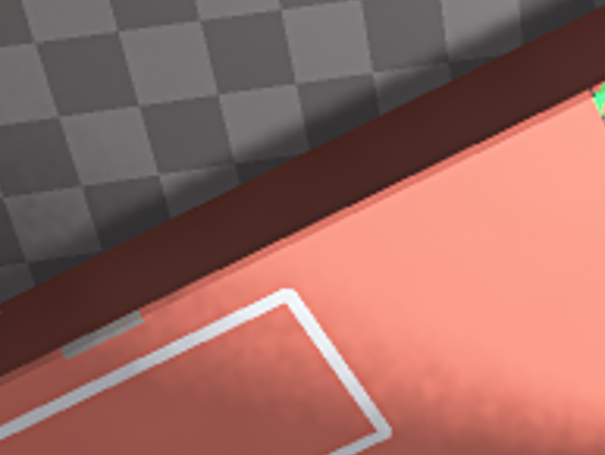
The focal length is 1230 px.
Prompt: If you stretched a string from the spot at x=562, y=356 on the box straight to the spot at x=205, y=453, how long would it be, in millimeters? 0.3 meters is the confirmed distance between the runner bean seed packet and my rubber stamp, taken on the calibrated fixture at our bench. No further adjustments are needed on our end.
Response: 53mm

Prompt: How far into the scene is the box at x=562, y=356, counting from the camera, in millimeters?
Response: 173mm

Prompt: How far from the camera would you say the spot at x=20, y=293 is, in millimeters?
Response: 192mm

